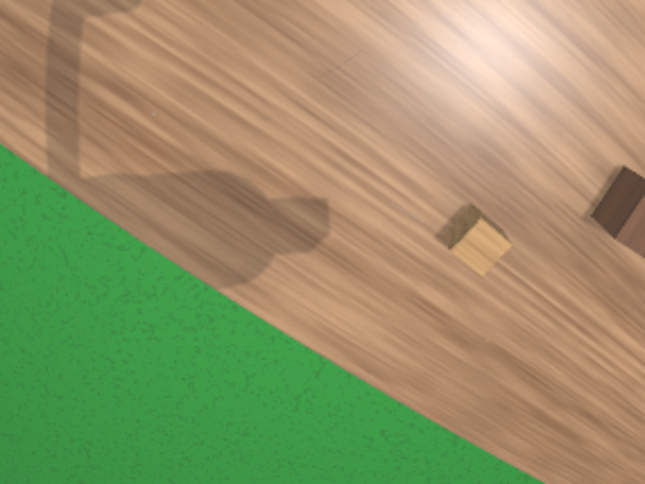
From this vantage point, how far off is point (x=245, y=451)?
1404 mm
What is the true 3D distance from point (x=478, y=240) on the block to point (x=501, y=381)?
119 mm
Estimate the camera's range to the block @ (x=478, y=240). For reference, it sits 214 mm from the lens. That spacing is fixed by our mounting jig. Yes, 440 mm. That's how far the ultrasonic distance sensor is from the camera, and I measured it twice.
214 mm
